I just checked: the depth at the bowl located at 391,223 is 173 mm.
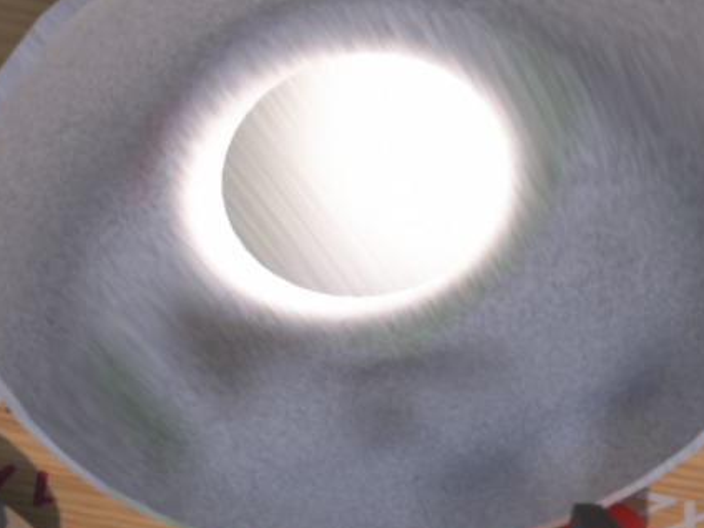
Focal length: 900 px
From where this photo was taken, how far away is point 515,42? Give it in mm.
150 millimeters
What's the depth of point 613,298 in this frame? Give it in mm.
171 millimeters
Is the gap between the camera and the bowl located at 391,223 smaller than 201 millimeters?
yes
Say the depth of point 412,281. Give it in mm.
182 millimeters
